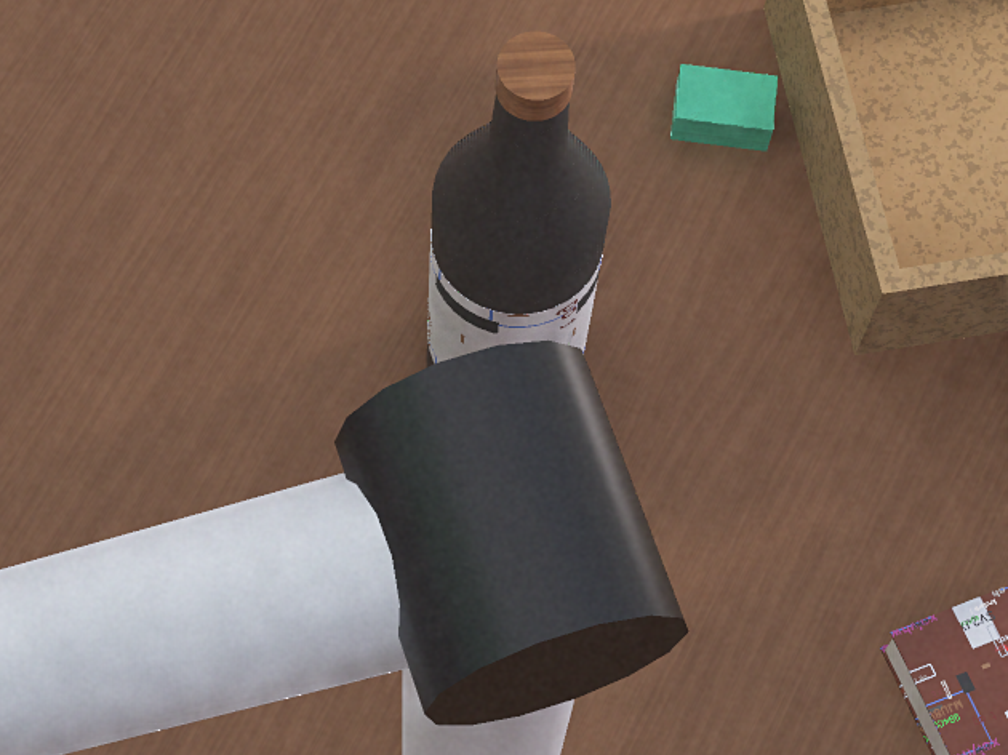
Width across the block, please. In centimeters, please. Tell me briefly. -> roughly 5.1 centimeters
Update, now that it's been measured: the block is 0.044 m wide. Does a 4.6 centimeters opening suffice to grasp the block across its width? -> Yes
